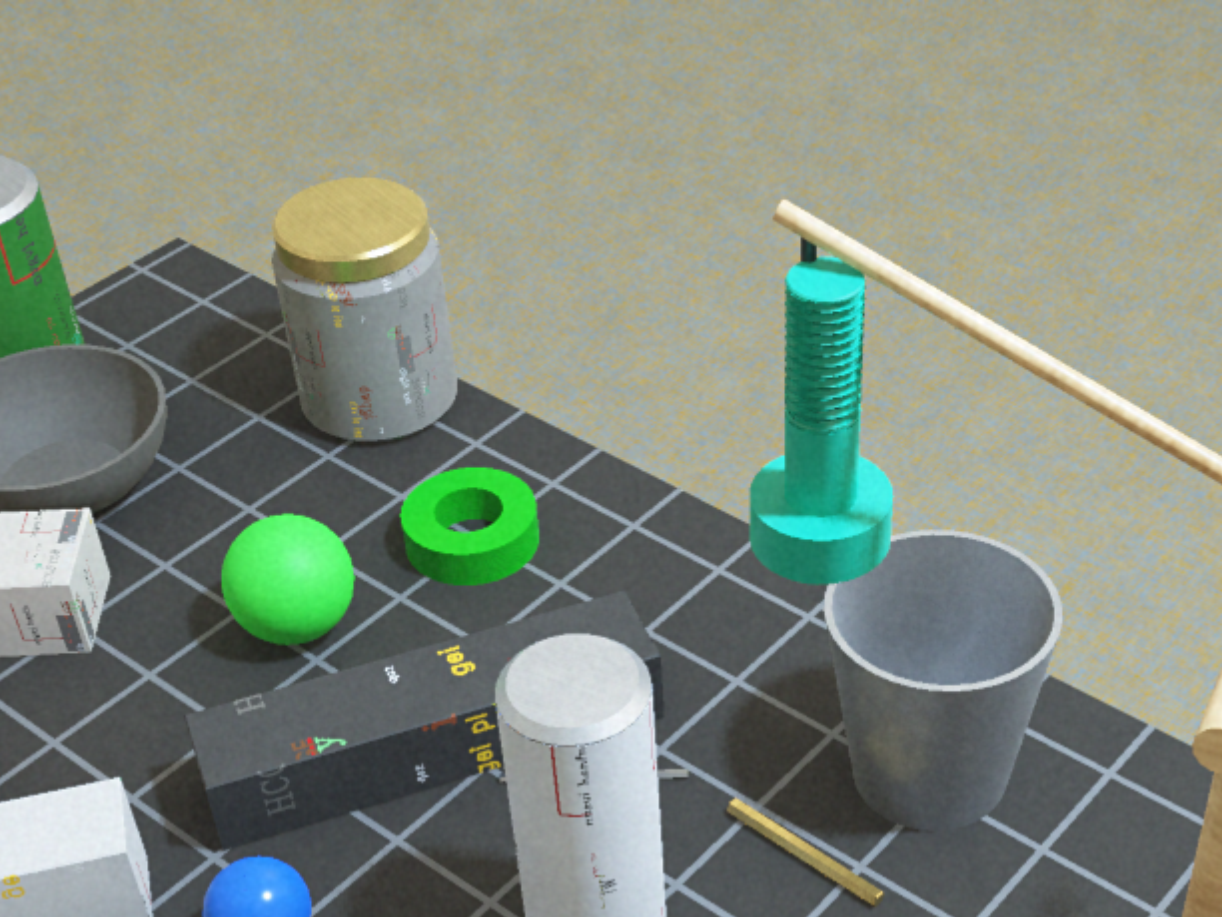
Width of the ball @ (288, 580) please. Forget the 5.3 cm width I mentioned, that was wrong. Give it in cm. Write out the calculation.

Depth ≈ 85.2 cm
Opposite edges: (222, 580), (352, 580)
Size in pixels = 352 - 222 = 130 px
Focal length ≈ 1990 px
Physical size = depth * size in pixels / focal length = 85.2 * 130 / 1990 = 5.6 cm
